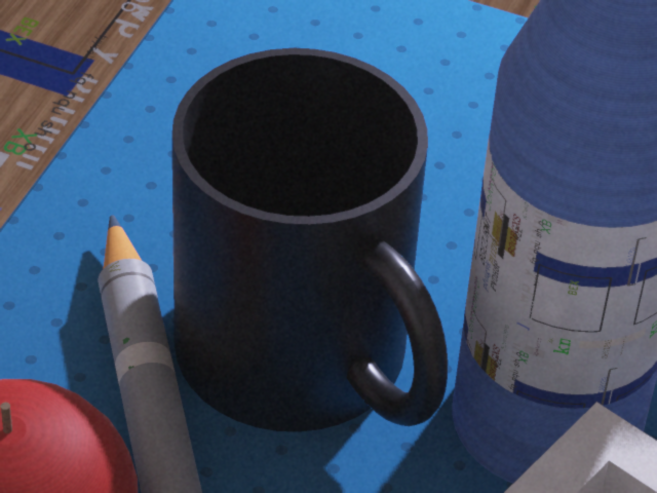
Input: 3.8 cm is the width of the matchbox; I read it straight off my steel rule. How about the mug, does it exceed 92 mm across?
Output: No
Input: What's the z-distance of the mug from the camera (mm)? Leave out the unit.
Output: 599
